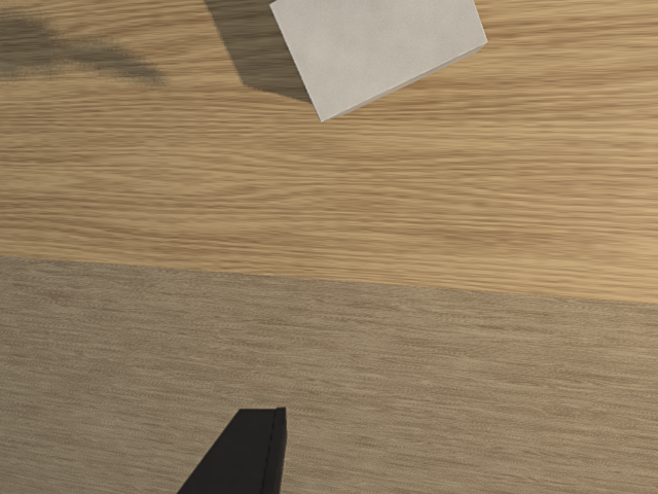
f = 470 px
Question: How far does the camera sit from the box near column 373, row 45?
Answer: 28 centimetres

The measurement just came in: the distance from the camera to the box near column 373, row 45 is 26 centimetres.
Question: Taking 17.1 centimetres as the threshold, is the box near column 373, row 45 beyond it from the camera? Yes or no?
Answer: Yes

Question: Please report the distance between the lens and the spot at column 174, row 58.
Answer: 38.2 centimetres

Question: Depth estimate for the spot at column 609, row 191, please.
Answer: 34.1 centimetres

